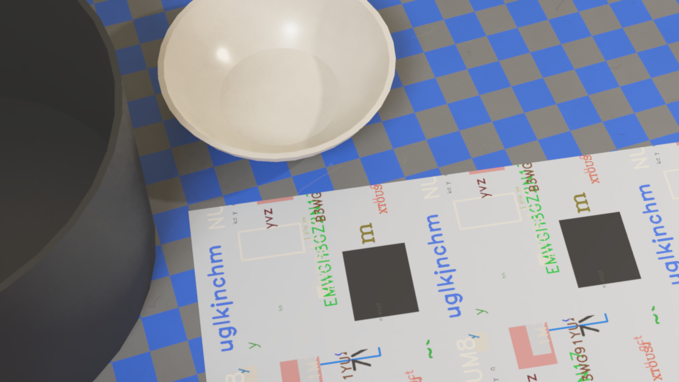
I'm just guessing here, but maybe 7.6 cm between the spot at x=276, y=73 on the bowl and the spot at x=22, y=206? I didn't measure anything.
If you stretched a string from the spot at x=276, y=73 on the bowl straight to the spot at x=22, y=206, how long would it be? 14.4 cm.
